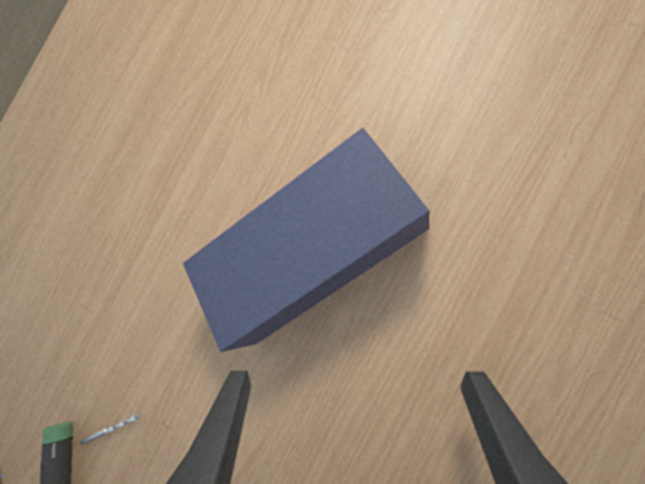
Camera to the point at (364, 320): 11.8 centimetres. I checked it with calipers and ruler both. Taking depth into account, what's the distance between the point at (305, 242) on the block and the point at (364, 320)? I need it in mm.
39 millimeters
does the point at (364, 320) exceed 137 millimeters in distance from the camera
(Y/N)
N
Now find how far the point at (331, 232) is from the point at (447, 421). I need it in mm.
74 millimeters
